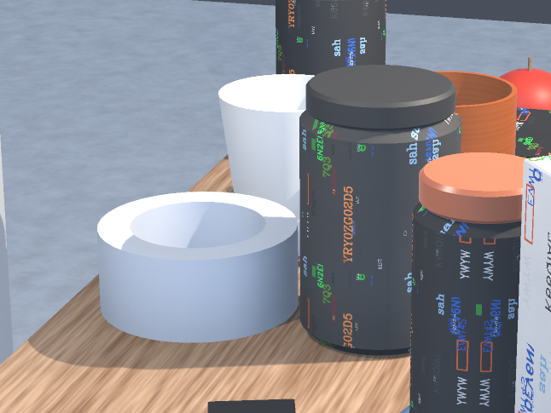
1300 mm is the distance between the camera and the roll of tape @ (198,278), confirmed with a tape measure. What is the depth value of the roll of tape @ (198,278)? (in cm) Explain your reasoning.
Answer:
Distance = 130.0 cm (from the question)
Answer: 130.0 cm
